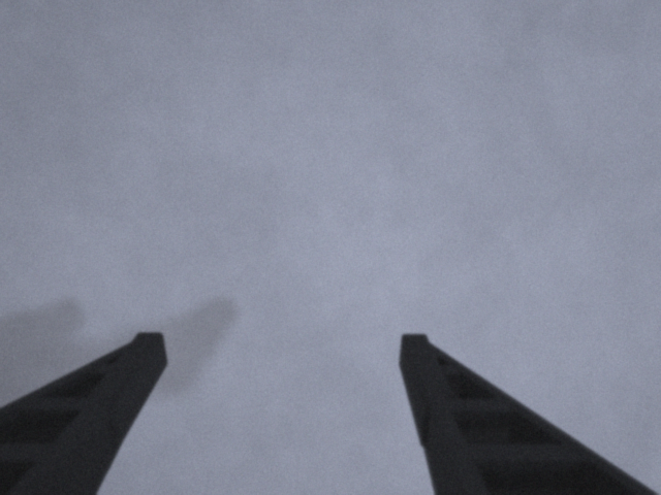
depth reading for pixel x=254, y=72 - 6.7 inches
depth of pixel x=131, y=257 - 6.4 inches
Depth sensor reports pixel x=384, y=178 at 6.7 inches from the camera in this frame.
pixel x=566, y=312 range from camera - 7.7 inches
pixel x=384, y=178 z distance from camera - 6.7 inches
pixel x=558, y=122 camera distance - 7.5 inches
